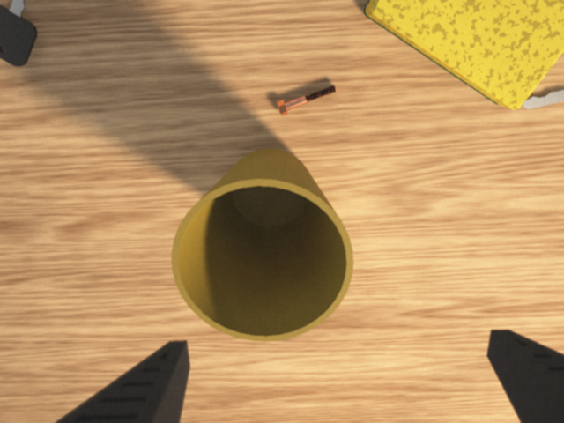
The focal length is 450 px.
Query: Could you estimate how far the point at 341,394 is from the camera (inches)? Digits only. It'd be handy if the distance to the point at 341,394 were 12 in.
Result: 13.9
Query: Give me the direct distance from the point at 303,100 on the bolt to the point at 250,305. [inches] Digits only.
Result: 4.8
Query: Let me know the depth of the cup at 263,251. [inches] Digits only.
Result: 10.6
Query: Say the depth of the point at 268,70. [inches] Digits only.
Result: 10.4
